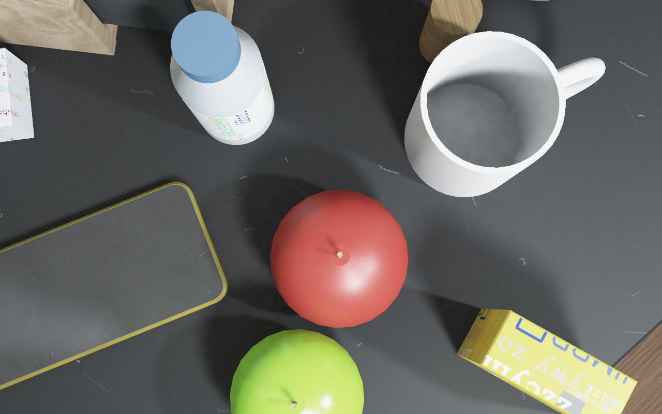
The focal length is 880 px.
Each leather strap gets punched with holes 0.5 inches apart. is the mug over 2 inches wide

Yes

